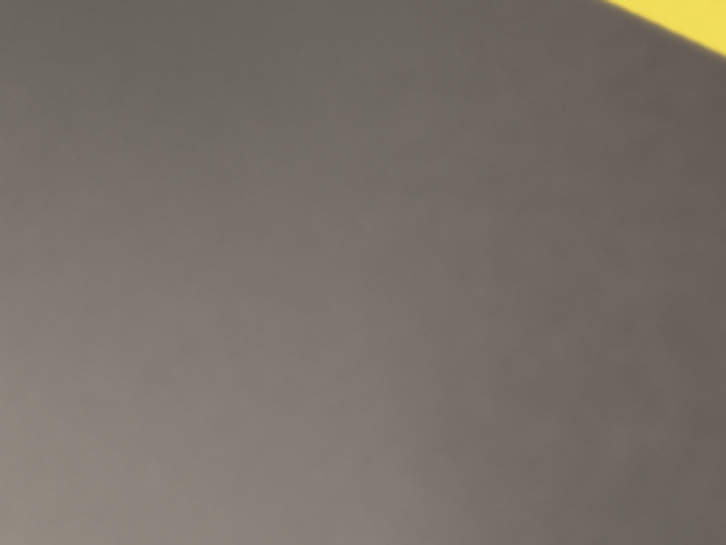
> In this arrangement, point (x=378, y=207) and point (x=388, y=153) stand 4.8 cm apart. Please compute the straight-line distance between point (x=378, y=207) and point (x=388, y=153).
4.8 cm
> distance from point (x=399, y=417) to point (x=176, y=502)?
25.1 cm
